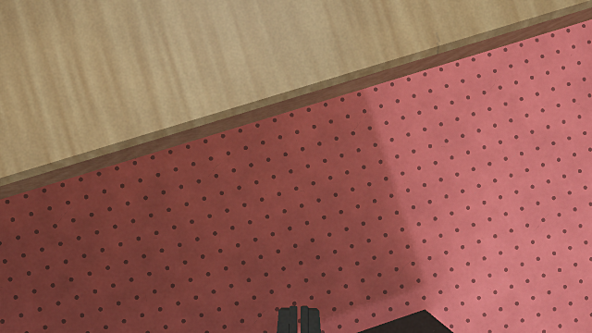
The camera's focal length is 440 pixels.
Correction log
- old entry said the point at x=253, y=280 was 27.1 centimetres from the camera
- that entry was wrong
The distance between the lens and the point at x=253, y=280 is 74.4 centimetres.
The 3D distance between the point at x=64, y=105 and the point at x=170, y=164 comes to 62.9 centimetres.
